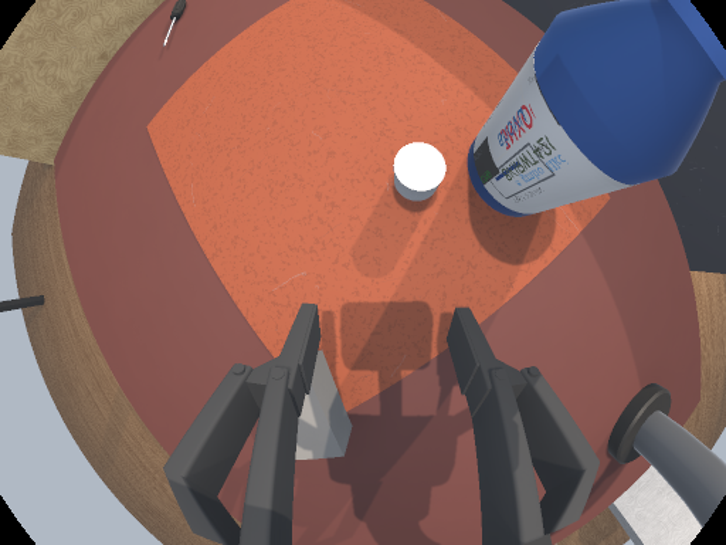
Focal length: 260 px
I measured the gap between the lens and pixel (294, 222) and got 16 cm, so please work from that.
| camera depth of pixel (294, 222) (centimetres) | 16 |
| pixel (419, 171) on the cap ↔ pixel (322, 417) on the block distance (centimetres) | 14.2 |
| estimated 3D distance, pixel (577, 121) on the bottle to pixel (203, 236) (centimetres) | 21.4 |
